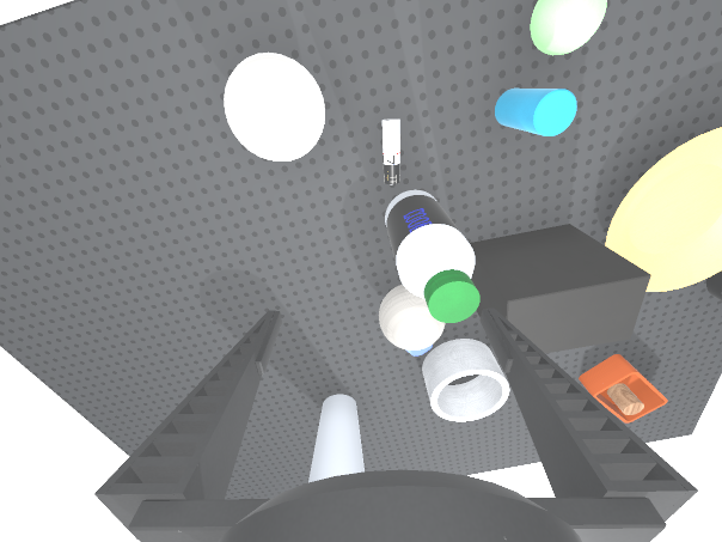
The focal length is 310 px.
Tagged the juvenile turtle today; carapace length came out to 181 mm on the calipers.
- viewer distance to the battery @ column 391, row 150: 251 mm
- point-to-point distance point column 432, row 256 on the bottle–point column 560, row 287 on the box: 111 mm
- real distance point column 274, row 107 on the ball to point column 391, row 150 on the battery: 100 mm
